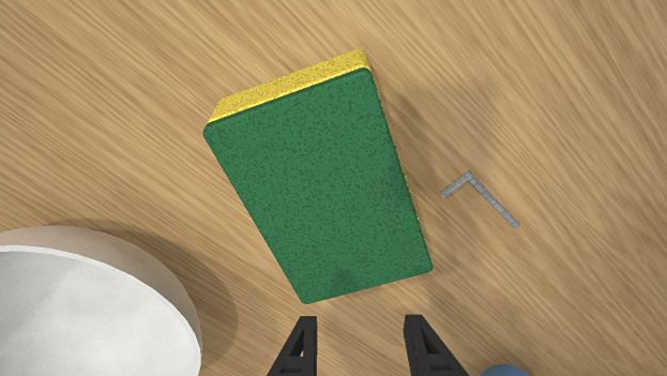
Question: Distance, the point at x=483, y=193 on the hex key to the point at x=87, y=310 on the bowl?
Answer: The distance is about 22.3cm.

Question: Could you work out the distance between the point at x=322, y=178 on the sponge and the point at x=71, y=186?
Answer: Approximately 12.4cm.

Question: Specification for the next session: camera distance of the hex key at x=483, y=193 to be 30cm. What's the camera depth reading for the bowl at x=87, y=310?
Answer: Roughly 23.9cm.

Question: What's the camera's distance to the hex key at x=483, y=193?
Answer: About 20cm.

